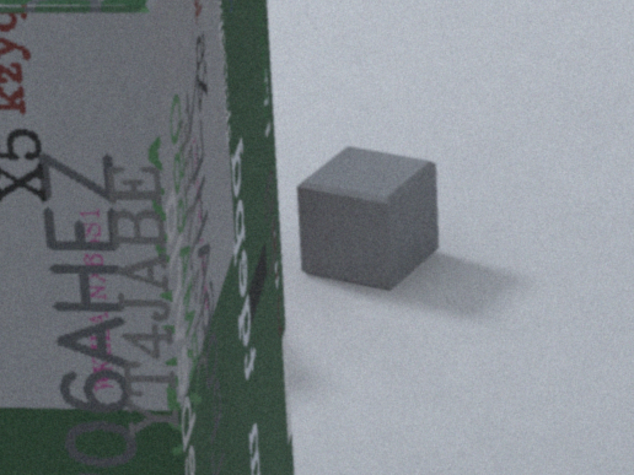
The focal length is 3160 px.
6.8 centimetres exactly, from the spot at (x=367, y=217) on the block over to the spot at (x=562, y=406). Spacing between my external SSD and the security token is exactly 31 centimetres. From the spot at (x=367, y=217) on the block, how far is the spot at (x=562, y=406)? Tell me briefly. The stated value is 6.8 centimetres.
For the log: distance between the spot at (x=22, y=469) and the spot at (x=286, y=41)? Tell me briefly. I get 37.5 centimetres.
